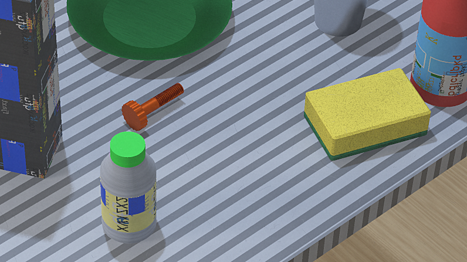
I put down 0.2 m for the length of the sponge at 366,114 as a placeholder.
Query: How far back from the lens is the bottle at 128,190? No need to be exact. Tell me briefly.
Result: 1.3 m.
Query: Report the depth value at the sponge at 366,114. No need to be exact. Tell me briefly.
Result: Approximately 1.4 m.
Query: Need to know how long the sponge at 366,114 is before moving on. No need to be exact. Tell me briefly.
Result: About 0.1 m, I think.
